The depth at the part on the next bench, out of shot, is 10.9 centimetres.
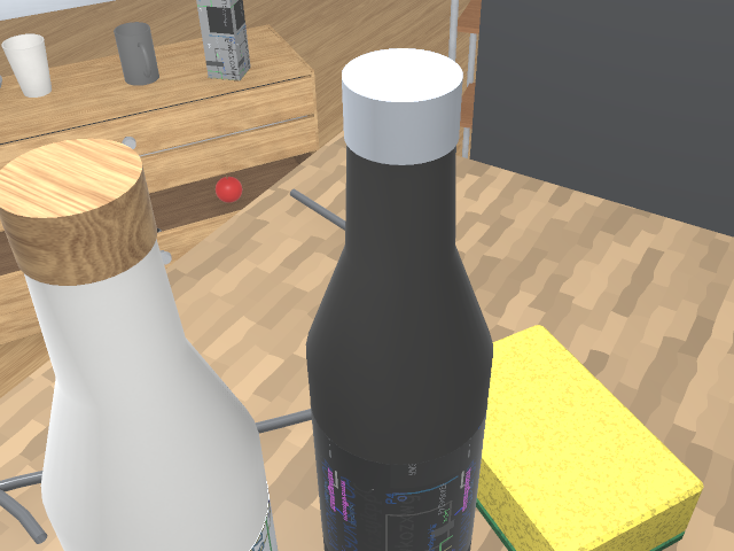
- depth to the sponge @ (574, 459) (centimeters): 34.1
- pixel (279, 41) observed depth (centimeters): 183.5
